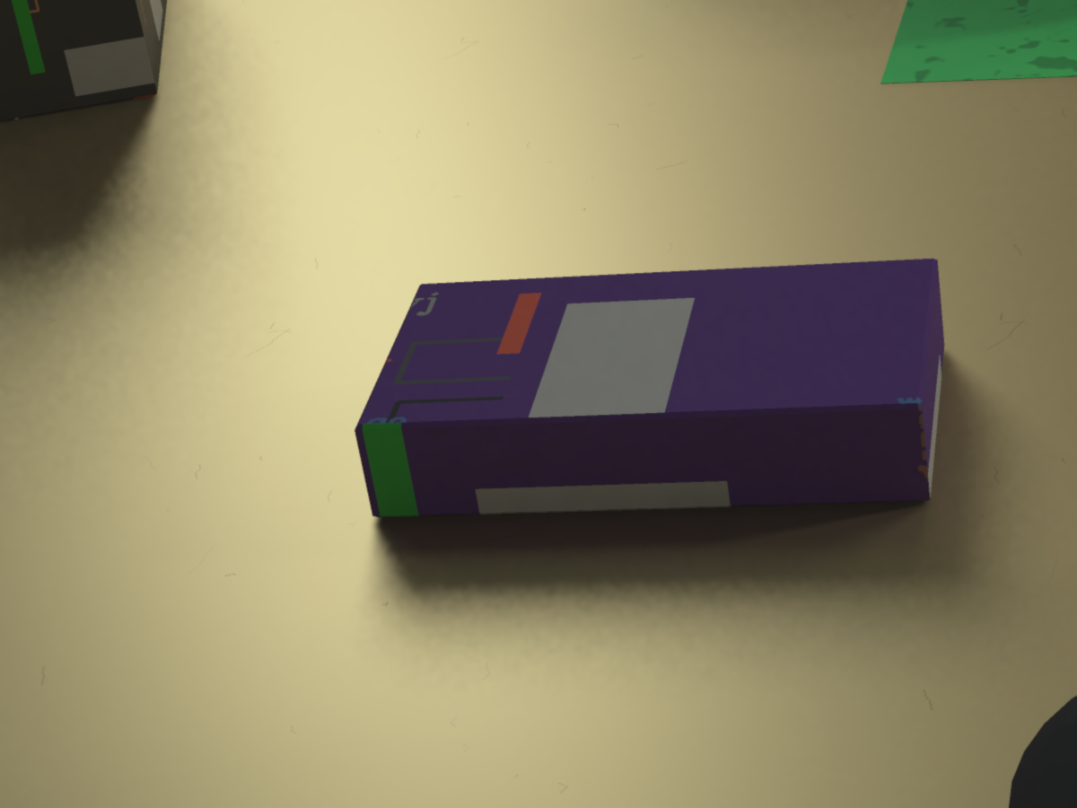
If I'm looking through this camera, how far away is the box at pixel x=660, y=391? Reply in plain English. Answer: 19 in, roughly.
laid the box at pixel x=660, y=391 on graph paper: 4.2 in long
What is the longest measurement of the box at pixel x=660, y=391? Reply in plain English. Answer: 4.2 in.
